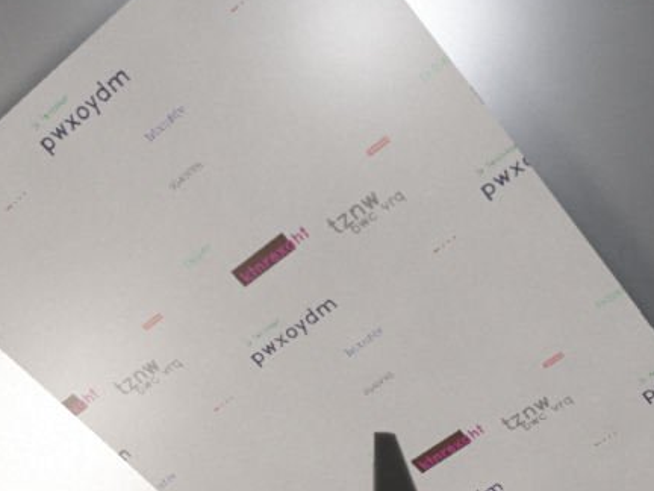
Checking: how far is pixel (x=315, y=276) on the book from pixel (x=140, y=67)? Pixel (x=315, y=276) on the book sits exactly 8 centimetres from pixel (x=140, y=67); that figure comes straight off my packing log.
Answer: It's 8 centimetres, as stated.
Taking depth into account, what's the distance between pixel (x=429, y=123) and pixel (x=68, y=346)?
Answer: It comes to 14 centimetres.
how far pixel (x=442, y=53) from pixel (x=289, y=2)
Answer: It comes to 4 centimetres.
